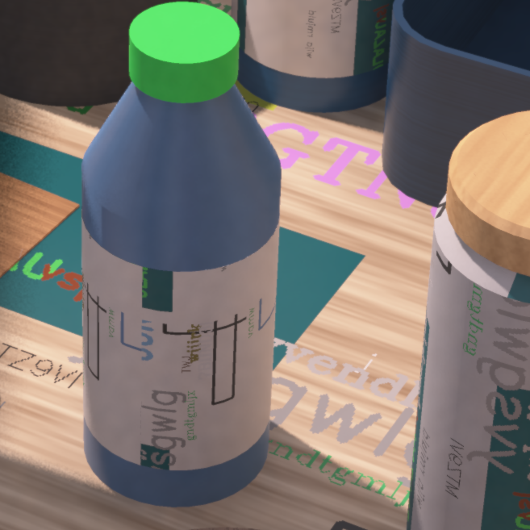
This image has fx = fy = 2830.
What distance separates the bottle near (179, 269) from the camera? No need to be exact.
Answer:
The bottle near (179, 269) sits about 0.79 meters away.
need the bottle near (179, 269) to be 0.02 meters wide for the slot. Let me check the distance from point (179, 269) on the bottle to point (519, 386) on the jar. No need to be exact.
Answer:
About 0.11 meters apart.
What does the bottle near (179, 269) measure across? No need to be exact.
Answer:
Somewhere near 0.06 meters.
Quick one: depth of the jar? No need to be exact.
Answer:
The jar sits about 0.73 meters away.
